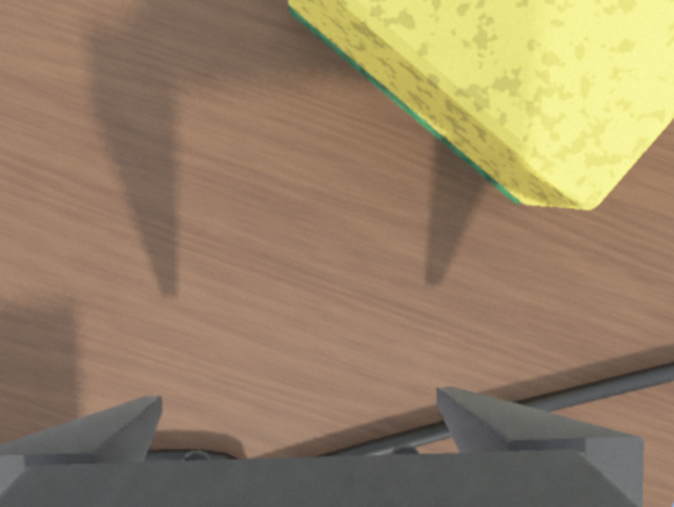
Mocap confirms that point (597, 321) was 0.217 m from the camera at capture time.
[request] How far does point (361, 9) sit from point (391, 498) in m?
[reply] around 0.118 m
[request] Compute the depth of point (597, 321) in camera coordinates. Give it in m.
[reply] 0.217 m
